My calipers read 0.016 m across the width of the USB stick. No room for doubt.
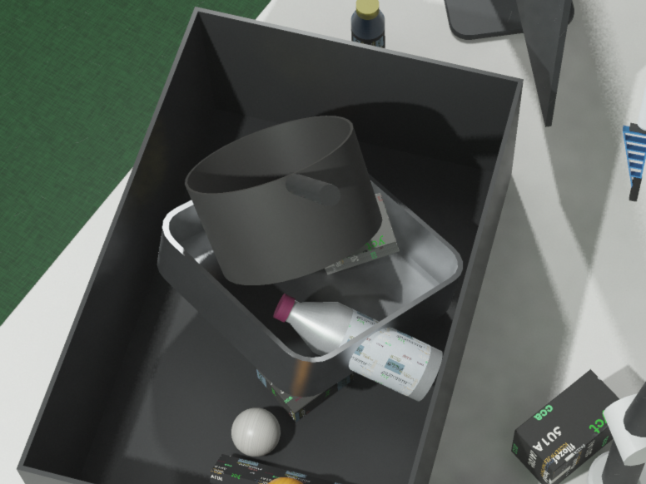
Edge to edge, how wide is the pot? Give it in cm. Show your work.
Distance ≈ 185.8 cm
Edges: (204, 229), (368, 174)
Size in pixels = √((368 - 204)² + (229 - 174)²) = 173 px
Focal length ≈ 1670 px
Physical size = distance × size in pixels / focal length = 185.8 × 173 / 1670 = 19.2 cm
